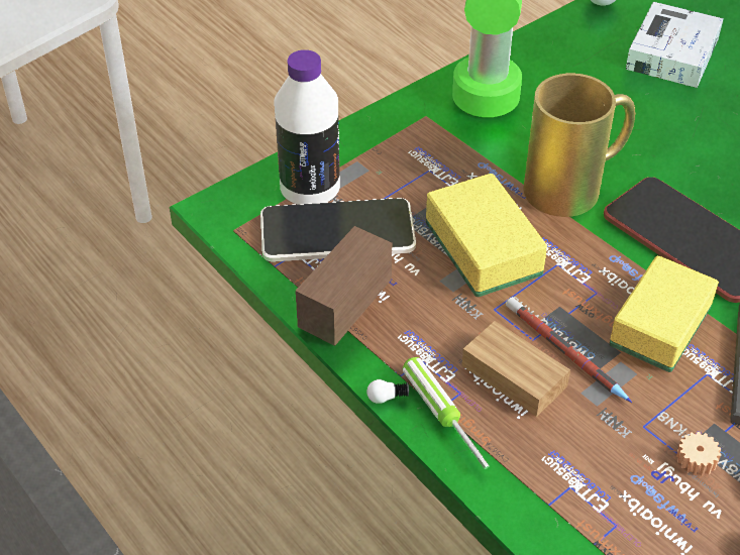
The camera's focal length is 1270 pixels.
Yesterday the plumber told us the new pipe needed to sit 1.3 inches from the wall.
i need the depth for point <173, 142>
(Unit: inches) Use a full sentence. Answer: The distance from the camera to point <173, 142> is 92.9 inches.
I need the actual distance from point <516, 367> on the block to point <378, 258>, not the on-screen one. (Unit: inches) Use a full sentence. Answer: The direct distance between point <516, 367> on the block and point <378, 258> works out to 6.1 inches.
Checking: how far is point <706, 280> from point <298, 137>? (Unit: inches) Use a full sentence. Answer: A straight line from point <706, 280> to point <298, 137> would be 15.1 inches long.
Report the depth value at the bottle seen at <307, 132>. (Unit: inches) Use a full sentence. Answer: The camera depth at the bottle seen at <307, 132> is 45.4 inches.
